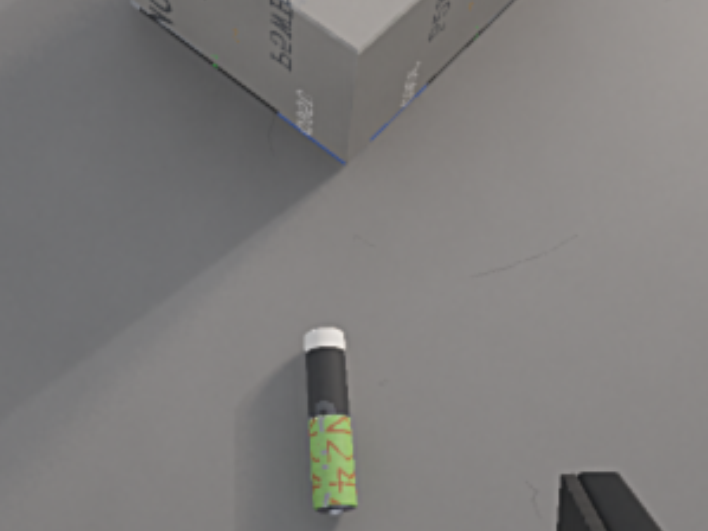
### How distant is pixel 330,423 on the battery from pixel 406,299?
4.4 cm

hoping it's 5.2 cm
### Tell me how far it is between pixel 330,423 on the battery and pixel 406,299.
4.4 cm

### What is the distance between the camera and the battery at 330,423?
21.4 cm

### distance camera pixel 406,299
24.1 cm

